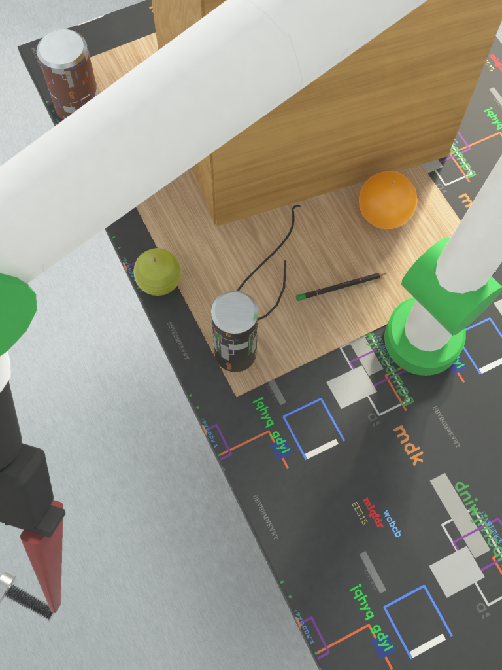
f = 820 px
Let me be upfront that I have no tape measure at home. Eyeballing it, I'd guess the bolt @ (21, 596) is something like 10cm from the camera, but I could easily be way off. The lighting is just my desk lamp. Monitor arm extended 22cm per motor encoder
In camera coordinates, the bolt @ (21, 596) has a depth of 64cm.
